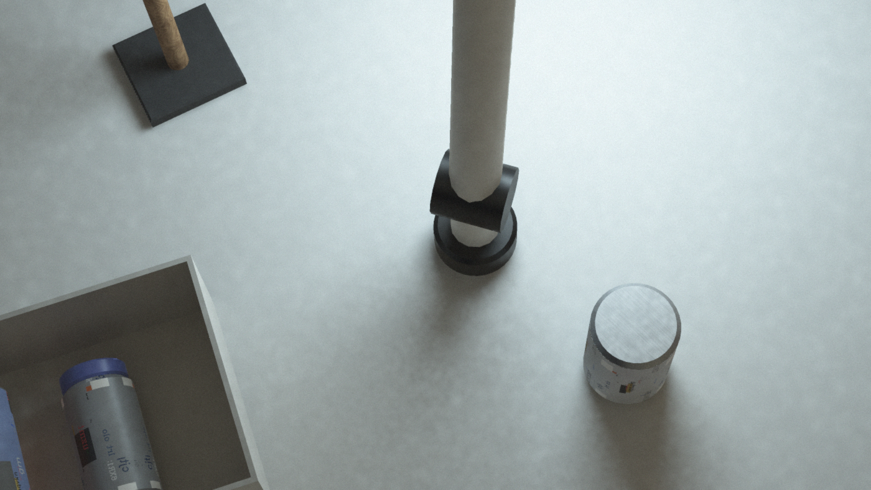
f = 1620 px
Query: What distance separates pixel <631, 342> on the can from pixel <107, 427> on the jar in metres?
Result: 0.44m.
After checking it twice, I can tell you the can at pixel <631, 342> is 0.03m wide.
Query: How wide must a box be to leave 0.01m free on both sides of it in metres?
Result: 0.05m.
